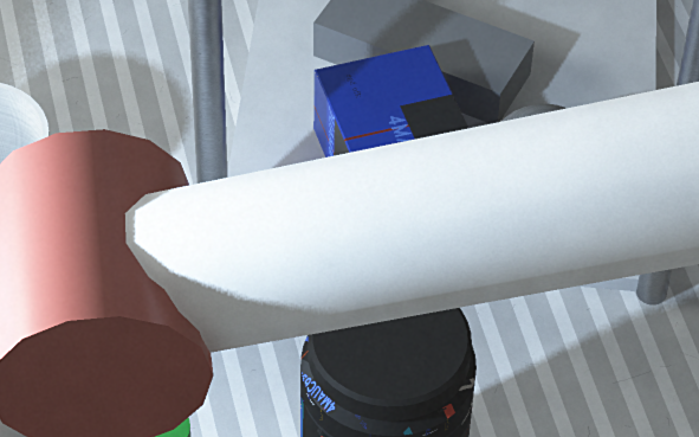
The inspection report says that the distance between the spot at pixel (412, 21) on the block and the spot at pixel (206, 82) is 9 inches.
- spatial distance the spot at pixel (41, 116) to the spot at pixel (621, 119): 22 inches
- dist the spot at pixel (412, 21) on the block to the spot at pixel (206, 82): 9 inches
